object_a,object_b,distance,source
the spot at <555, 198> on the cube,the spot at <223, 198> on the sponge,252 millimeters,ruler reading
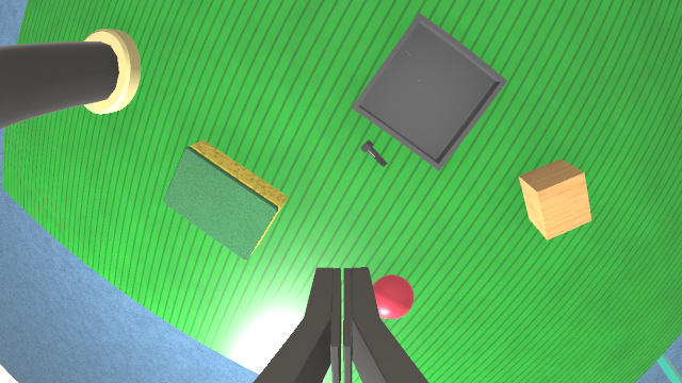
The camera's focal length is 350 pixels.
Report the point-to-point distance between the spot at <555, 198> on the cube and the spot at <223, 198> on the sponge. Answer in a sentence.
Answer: I get 252 millimeters.
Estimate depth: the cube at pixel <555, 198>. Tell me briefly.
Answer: 222 millimeters from the camera.
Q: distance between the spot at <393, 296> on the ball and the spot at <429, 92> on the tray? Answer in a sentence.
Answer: It comes to 161 millimeters.
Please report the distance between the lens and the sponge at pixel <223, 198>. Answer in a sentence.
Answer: It's 267 millimeters away.
